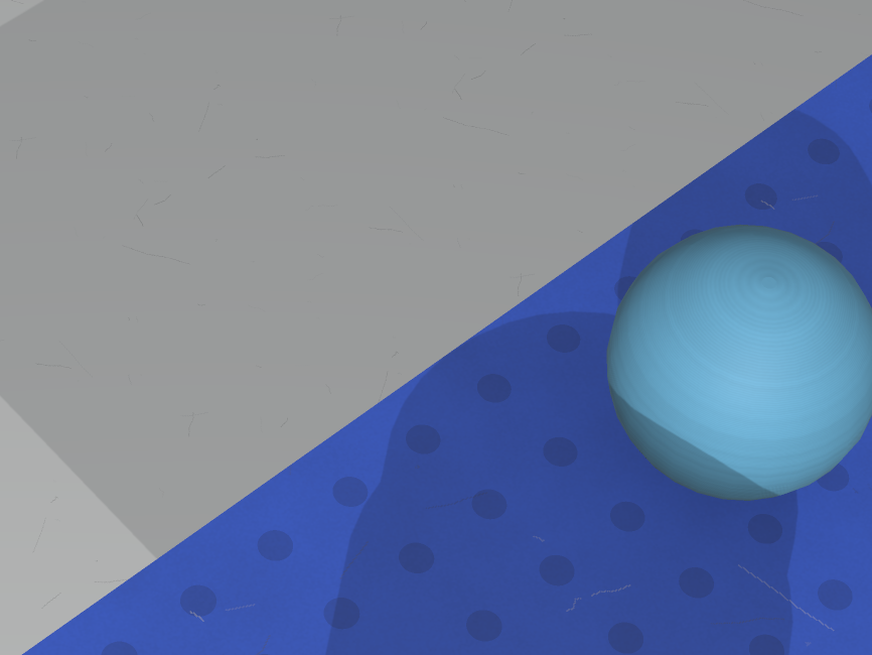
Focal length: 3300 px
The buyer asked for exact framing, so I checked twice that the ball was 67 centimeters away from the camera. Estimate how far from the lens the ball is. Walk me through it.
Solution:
Distance = 67.0 cm (as stated)
Answer: 67.0 cm
